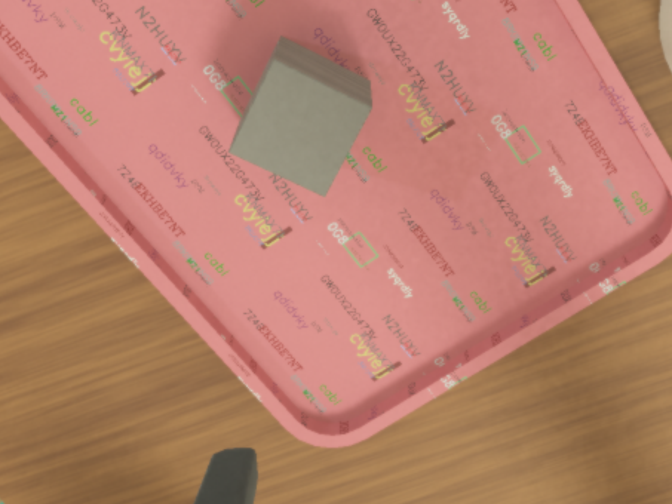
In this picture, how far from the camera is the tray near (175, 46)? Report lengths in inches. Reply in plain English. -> Looks like 13.8 inches.
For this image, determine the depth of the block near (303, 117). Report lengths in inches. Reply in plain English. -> Close to 12.7 inches.
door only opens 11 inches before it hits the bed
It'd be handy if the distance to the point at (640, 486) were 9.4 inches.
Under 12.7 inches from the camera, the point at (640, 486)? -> No
